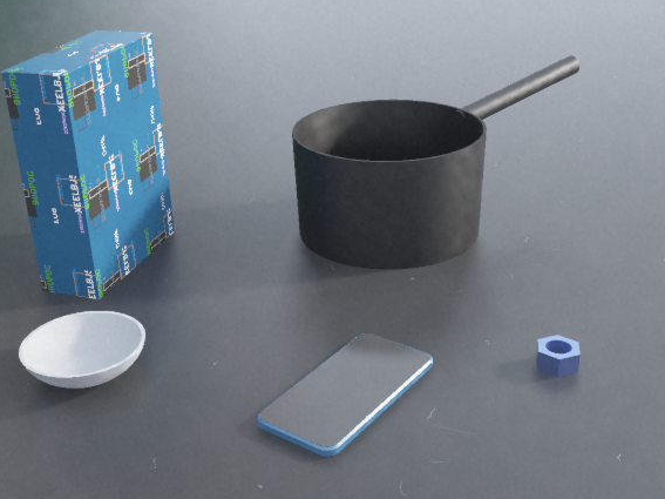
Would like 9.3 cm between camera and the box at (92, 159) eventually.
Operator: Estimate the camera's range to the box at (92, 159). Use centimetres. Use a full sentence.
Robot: The distance between the lens and the box at (92, 159) is 83.1 cm.
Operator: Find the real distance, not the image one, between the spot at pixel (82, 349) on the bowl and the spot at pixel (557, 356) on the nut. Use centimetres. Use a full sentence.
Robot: A straight line from the spot at pixel (82, 349) on the bowl to the spot at pixel (557, 356) on the nut would be 39.9 cm long.
